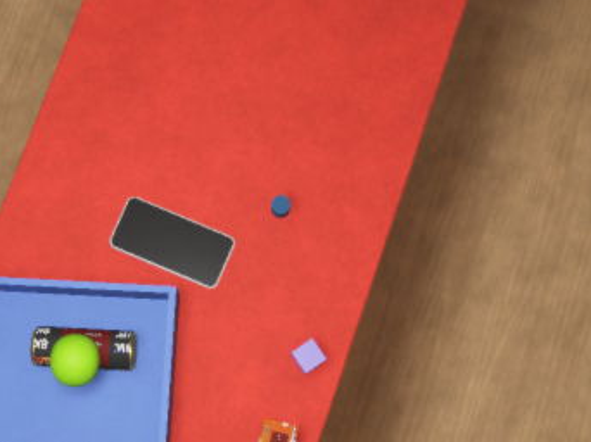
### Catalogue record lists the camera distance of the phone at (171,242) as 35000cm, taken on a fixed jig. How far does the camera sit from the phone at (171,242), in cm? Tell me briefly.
It looks closer to 172cm, so I'd double-check that 35000cm.

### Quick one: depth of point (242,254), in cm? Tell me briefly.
Around 172cm.

